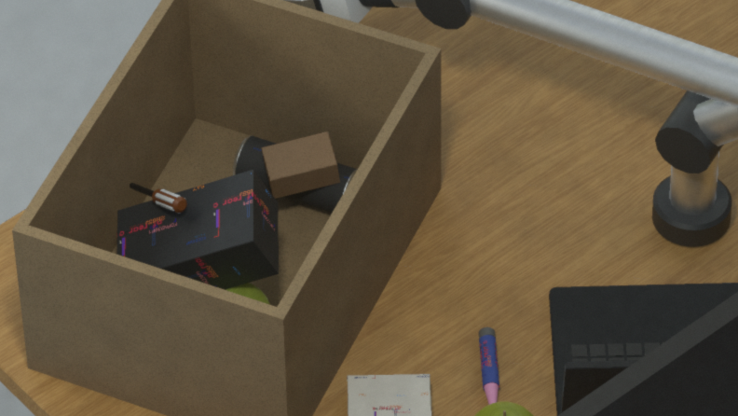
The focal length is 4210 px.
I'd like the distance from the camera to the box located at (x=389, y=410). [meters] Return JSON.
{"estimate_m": 4.32}
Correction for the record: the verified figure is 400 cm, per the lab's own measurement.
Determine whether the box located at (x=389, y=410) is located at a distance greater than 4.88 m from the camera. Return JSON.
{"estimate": false}
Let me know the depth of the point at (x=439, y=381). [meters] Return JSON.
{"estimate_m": 4.06}
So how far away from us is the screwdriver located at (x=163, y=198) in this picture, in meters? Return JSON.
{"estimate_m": 4.03}
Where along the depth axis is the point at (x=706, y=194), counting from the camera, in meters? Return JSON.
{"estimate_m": 4.13}
